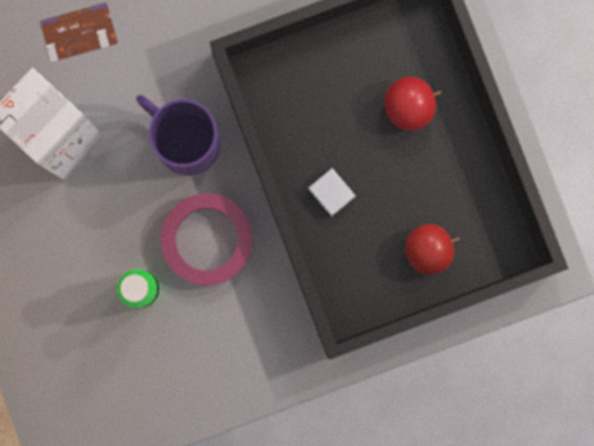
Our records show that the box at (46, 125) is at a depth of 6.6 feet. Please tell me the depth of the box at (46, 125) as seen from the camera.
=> 6.6 feet
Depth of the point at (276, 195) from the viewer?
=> About 7.2 feet
